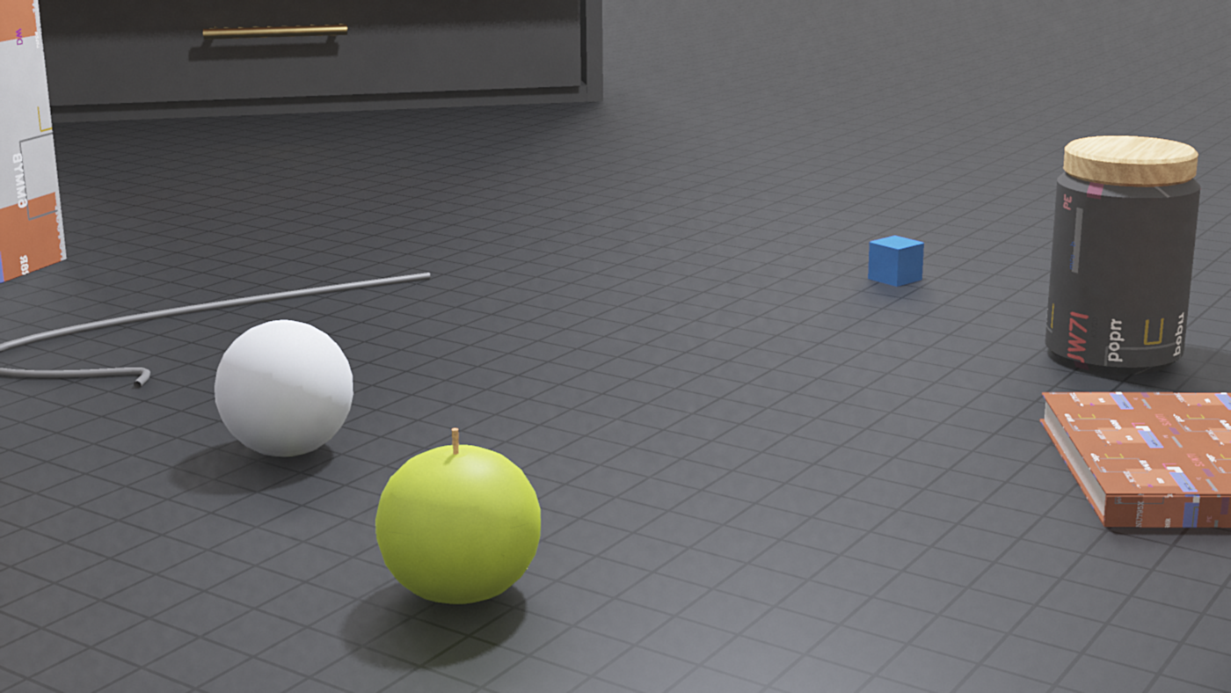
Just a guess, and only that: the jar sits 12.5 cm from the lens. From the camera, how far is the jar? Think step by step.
Real size ≈ 13.3 cm
Endpoints: (1111, 373), (1133, 137)
Size in the image = √((1133 - 1111)² + (373 - 137)²) = 237 px
Focal length ≈ 1670 px
Distance from the camera = focal length · real size / size in the image = 1670 · 13.3 / 237 = 93.7 cm
